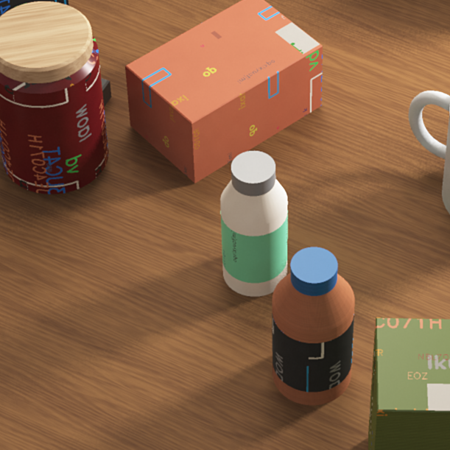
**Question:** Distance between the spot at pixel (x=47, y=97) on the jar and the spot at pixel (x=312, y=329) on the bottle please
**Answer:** ~263 millimetres

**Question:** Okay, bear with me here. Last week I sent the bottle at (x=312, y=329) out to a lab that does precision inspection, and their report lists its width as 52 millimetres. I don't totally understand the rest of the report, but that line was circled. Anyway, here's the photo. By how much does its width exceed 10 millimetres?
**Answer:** 42 millimetres

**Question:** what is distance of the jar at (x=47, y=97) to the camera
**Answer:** ~1243 millimetres

